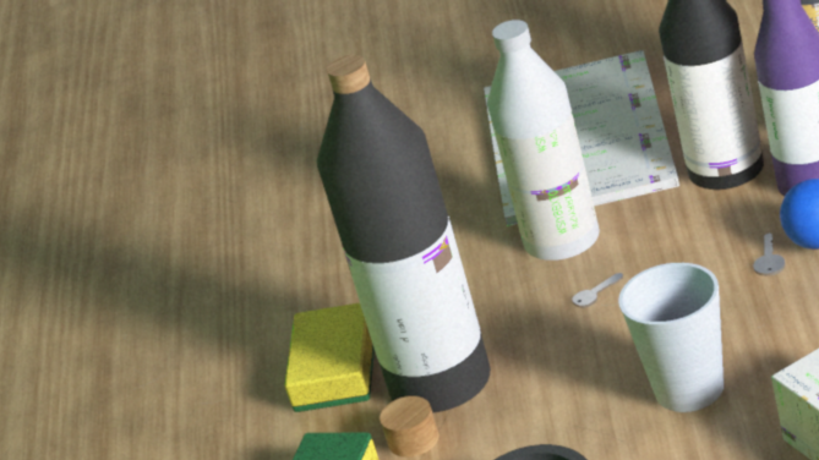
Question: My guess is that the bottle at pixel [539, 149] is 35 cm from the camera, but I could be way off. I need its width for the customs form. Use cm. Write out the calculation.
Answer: Depth ≈ 206.6 cm
Opposite edges: (498, 149), (574, 130)
Apparent size = √((574 − 498)² + (149 − 130)²) = 78 px
Focal length ≈ 2420 px
Real size = depth × apparent size ÷ focal length = 206.6 × 78 ÷ 2420 = 6.7 cm
